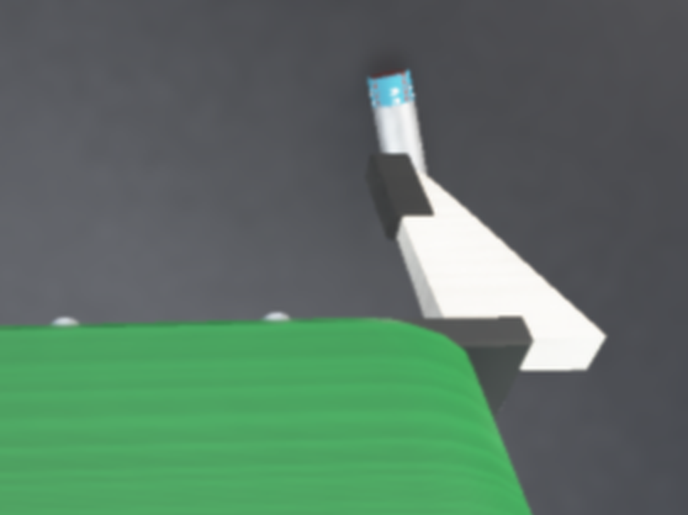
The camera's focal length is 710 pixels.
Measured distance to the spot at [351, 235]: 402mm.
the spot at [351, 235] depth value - 402mm
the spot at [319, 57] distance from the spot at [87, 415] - 270mm
